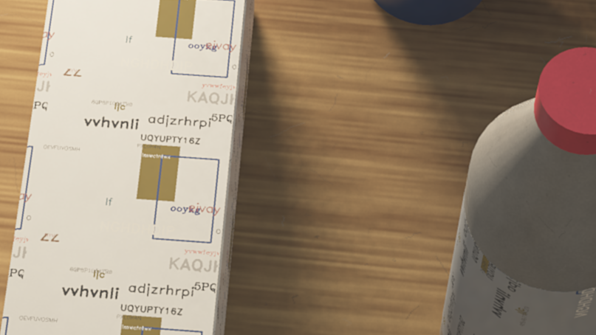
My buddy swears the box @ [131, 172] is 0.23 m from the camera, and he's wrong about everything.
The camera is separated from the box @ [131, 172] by 0.81 m.
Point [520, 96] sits 0.904 m from the camera.
